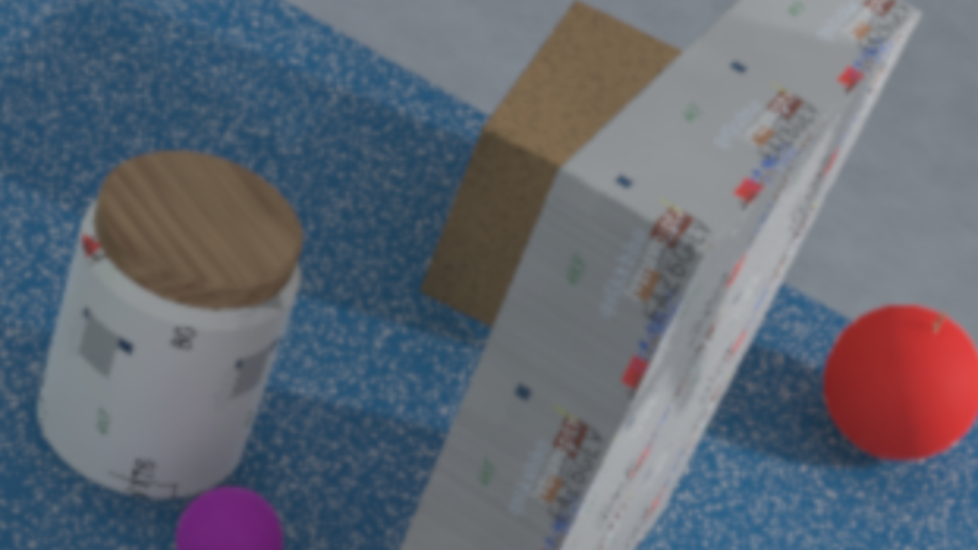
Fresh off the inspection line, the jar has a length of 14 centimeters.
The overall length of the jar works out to 14 centimeters.
